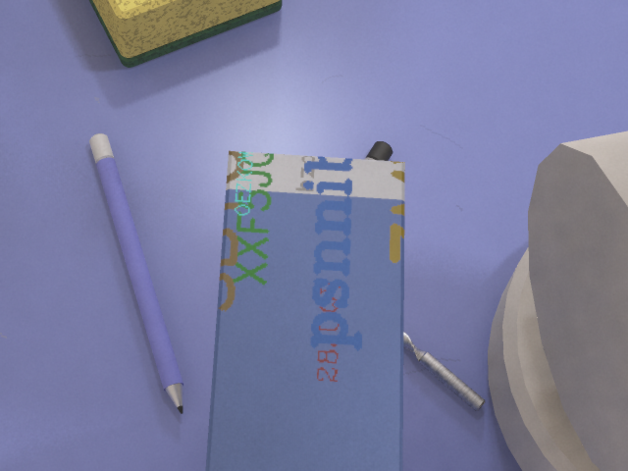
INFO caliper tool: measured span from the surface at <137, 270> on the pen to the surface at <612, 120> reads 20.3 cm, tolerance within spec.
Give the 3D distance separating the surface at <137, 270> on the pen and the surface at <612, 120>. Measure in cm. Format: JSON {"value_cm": 20.3}
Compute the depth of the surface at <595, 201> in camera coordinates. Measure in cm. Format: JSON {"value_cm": 37.5}
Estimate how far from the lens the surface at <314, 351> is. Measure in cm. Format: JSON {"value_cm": 28.1}
